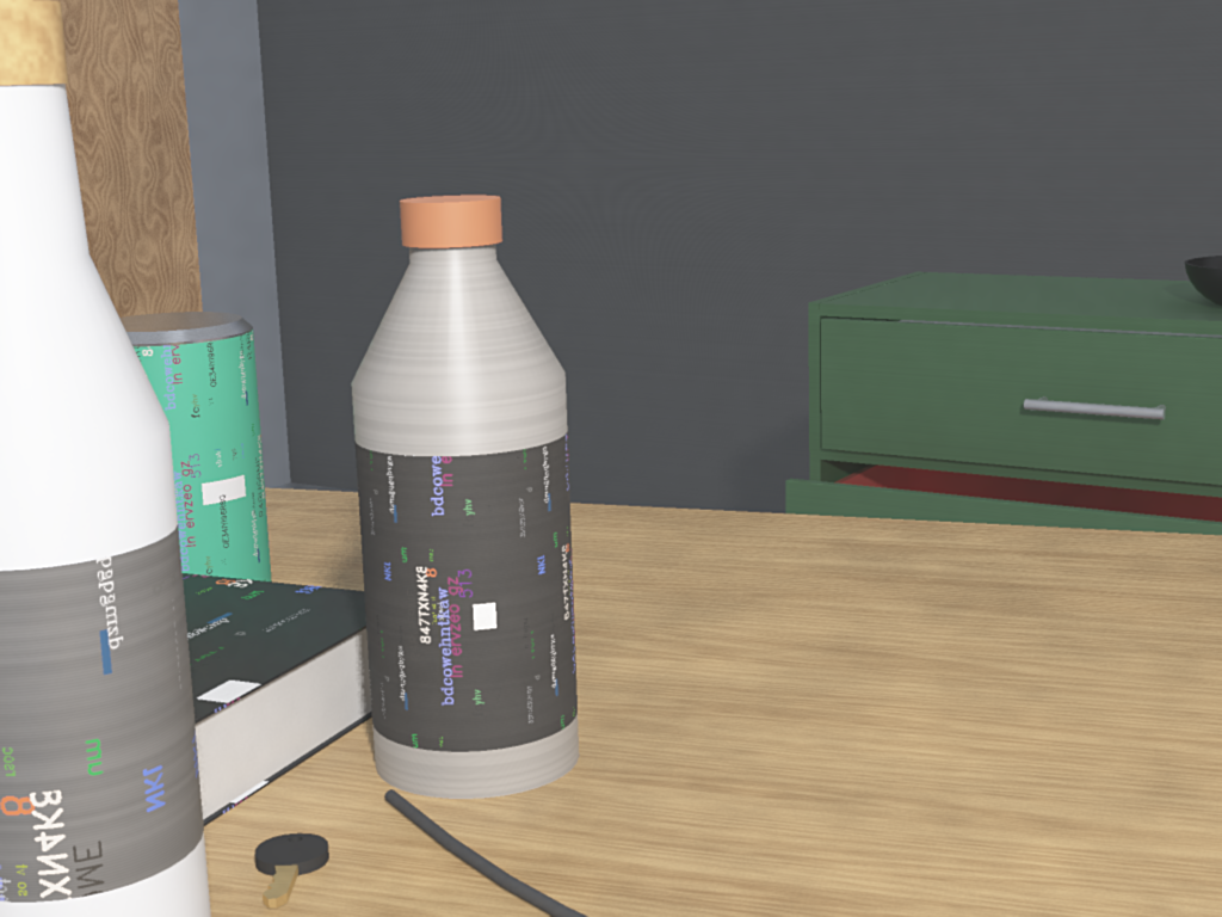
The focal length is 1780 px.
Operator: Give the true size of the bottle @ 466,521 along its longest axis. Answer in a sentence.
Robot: Along its longest axis, the bottle @ 466,521 measures 18cm.
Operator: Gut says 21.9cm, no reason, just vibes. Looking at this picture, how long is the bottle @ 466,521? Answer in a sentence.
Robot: The span of the bottle @ 466,521 along its longest direction is 18cm.
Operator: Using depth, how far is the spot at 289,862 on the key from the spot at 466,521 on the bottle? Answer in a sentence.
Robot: A string stretched from the spot at 289,862 on the key to the spot at 466,521 on the bottle would measure 10.8cm.
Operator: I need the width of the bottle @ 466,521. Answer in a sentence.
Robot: The true width of the bottle @ 466,521 is 6.3cm.
